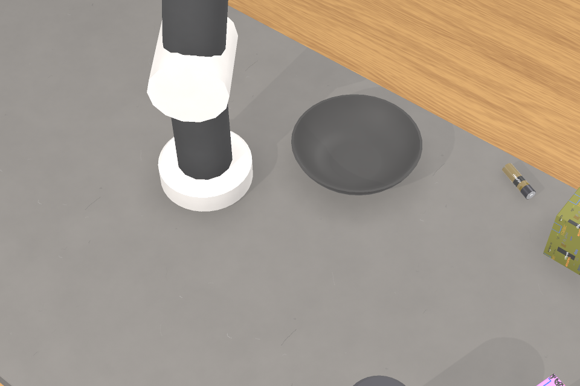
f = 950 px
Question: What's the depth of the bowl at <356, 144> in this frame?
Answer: 1.198 metres

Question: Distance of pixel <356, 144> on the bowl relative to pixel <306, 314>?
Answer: 0.255 metres

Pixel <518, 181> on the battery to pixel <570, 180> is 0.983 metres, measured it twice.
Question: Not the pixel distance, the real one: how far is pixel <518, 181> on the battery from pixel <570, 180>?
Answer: 0.983 metres

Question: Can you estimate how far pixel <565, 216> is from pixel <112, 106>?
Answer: 0.574 metres

